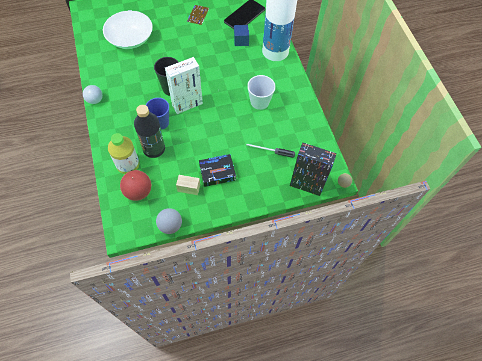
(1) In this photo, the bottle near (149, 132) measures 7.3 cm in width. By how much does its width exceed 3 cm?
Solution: 4.3 cm
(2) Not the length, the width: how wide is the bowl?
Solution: 18.4 cm
